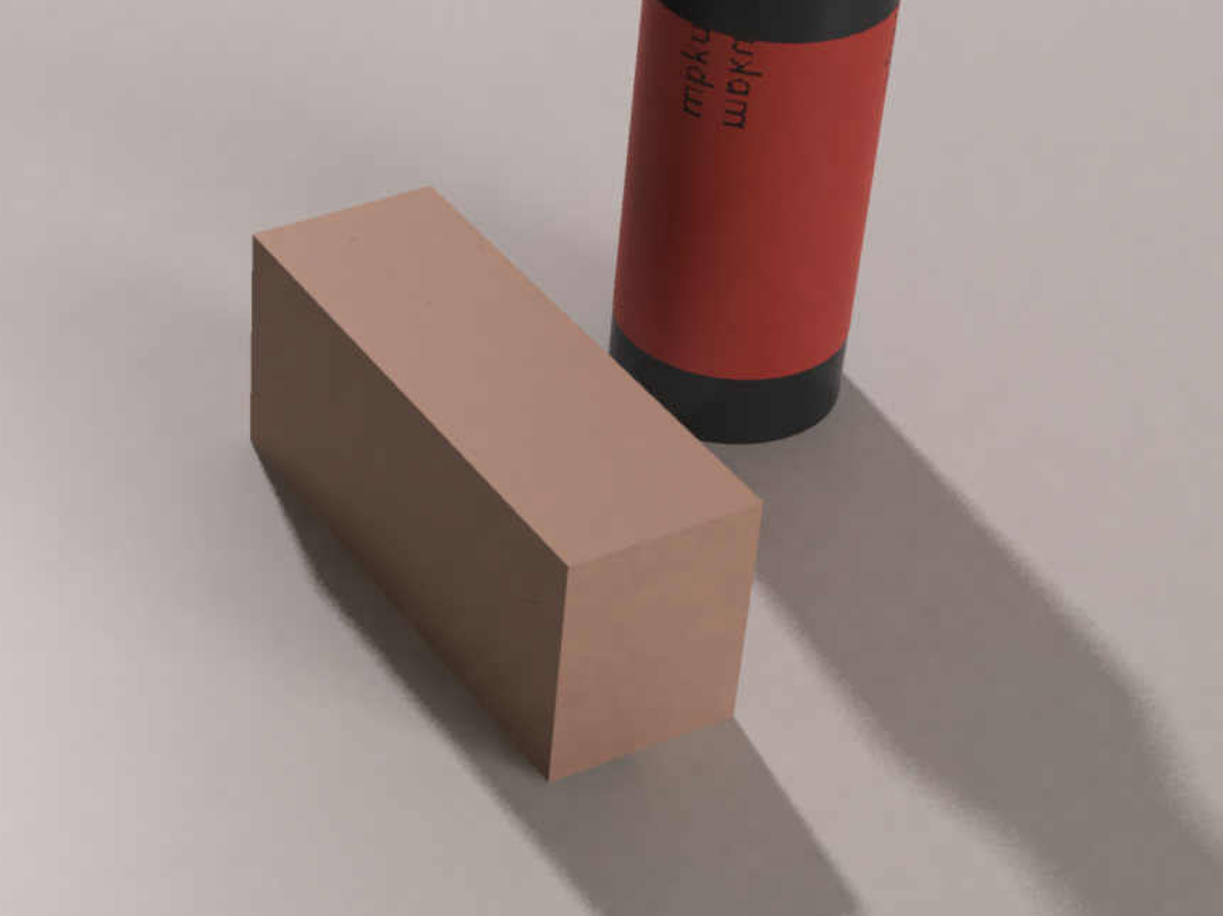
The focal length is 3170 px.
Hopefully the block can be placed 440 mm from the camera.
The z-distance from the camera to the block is 512 mm.
